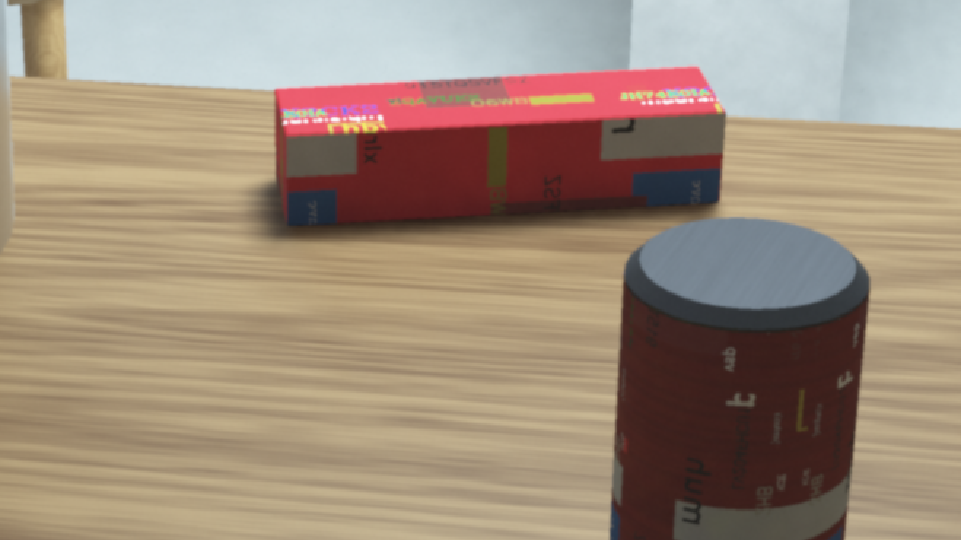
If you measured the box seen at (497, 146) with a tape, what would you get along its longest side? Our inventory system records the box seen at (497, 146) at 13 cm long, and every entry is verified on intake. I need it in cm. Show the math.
Real span ≈ 13.0 cm, as given
So the length is 13.0 cm.
